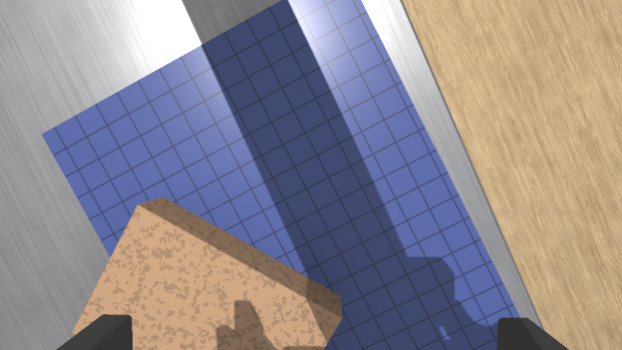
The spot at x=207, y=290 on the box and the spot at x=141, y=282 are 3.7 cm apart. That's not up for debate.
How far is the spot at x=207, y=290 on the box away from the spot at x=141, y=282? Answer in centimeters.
3.7 cm
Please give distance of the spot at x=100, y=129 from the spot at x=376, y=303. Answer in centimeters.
approximately 20.3 cm
